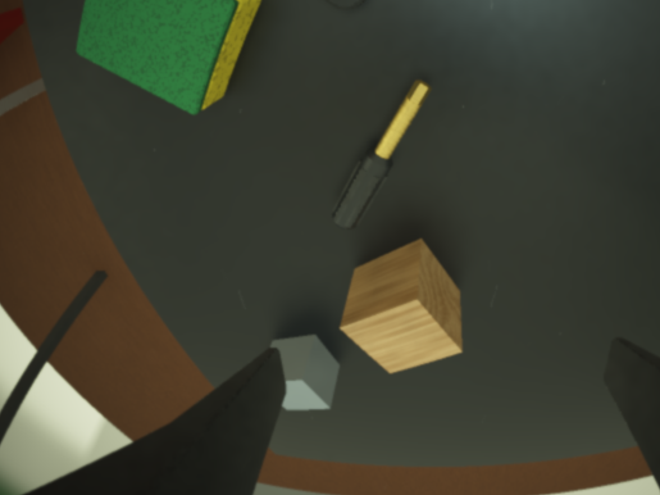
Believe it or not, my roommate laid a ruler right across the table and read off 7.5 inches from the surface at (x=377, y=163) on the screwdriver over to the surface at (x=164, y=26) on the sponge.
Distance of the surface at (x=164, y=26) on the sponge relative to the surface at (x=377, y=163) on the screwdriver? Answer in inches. 7.5 inches
